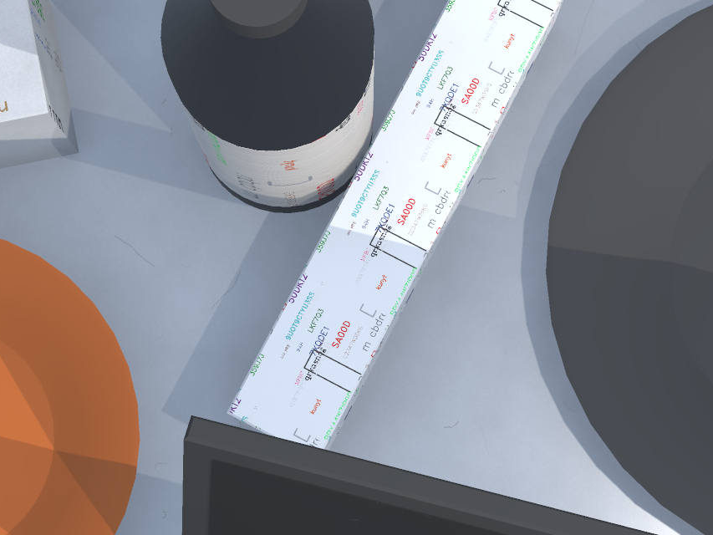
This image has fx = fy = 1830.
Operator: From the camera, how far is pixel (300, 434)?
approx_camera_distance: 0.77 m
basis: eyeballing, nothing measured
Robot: 0.67 m
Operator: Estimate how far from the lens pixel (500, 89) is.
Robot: 0.69 m
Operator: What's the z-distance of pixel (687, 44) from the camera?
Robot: 0.72 m
